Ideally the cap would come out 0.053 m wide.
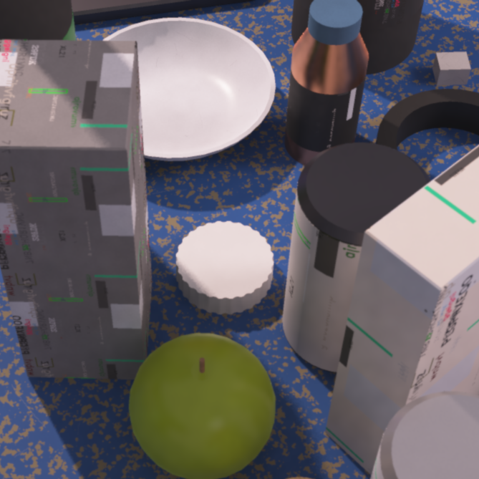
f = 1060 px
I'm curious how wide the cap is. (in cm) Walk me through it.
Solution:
Depth ~ 61.3 cm
Edge pixels: (176, 267), (273, 267)
Apparent span = 273 - 176 = 97 px
Actual span = depth * apparent span / focal length = 61.3 * 97 / 1060 = 5.6 cm
